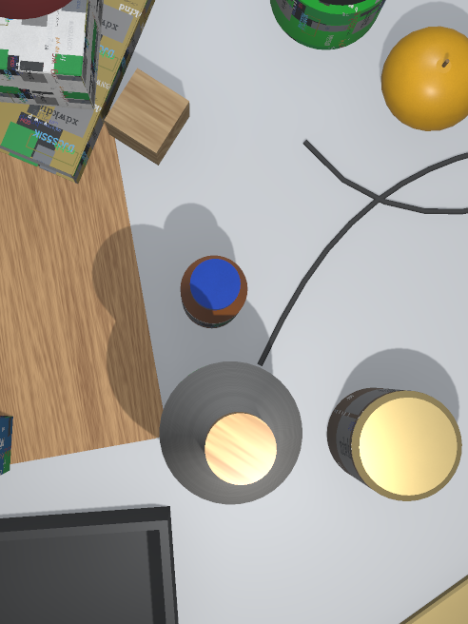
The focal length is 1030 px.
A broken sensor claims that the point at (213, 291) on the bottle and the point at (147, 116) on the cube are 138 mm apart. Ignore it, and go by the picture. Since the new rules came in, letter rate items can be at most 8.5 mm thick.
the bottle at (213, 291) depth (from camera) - 611 mm.
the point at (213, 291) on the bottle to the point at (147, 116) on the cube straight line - 153 mm.
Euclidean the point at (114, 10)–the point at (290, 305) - 236 mm.
